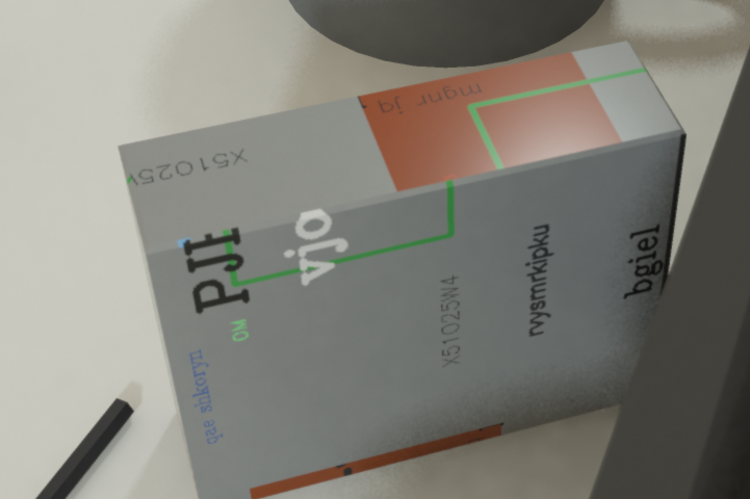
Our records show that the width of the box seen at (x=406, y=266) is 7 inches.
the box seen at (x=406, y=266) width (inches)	7
